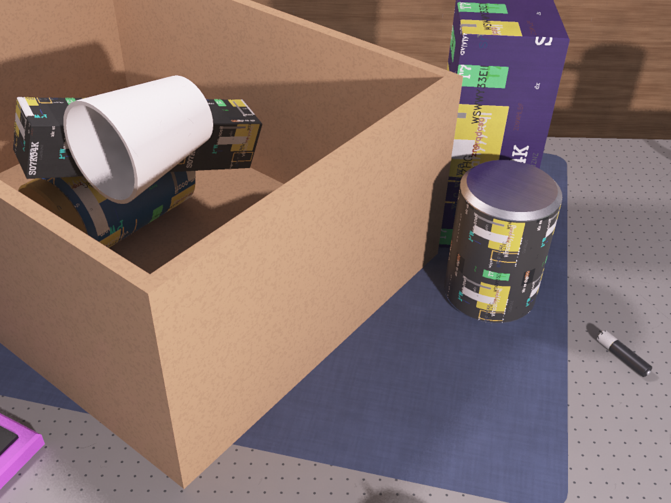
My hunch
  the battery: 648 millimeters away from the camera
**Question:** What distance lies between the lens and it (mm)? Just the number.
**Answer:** 573

